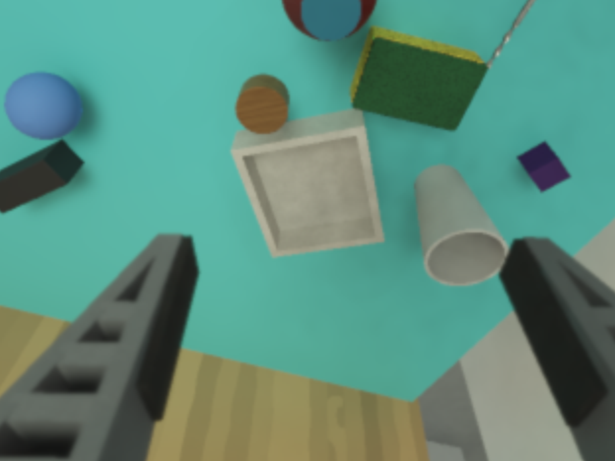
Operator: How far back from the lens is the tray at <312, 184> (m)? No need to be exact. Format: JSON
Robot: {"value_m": 0.43}
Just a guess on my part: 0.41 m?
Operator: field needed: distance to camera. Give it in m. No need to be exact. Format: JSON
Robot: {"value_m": 0.43}
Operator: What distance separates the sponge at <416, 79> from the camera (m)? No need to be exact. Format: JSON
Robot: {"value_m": 0.32}
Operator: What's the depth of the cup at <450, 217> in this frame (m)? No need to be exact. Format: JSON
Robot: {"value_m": 0.35}
